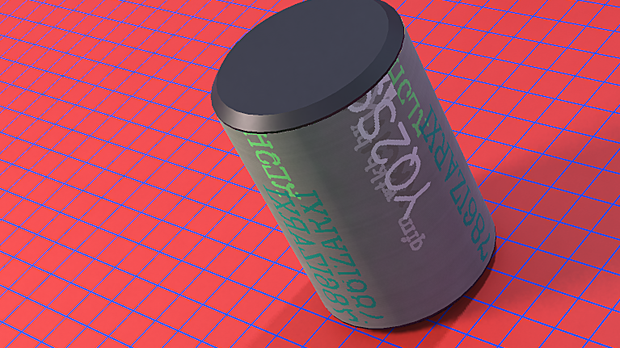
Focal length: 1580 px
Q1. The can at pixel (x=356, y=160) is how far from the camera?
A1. 54.4 cm

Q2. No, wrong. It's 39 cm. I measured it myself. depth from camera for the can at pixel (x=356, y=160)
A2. 39 cm

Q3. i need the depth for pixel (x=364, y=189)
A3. 39.5 cm

